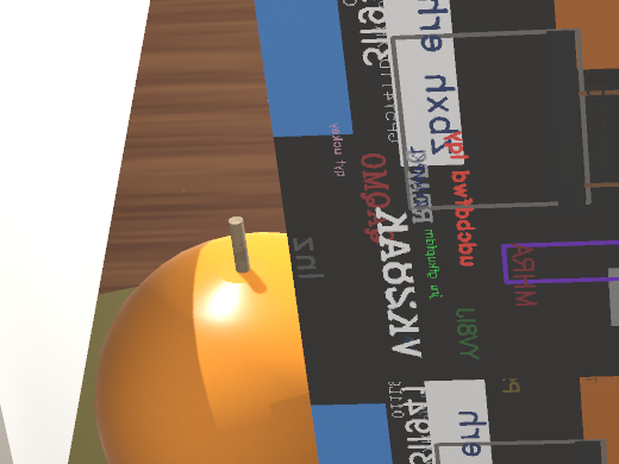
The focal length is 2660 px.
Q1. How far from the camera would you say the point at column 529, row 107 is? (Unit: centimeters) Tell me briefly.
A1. It's 36 cm away.

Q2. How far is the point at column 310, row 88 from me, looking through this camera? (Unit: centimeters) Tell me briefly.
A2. It's about 36 cm away.

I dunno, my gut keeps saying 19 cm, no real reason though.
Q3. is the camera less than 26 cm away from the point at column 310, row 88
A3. No.

